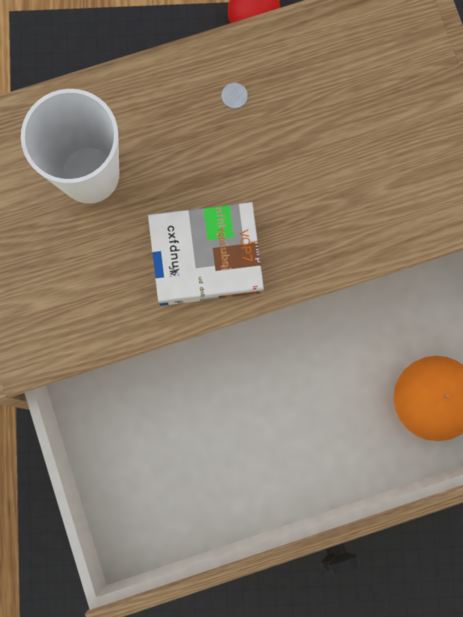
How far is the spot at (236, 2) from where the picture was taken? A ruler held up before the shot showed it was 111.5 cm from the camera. 111.5 cm
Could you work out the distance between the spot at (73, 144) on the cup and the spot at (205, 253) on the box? 11.4 cm
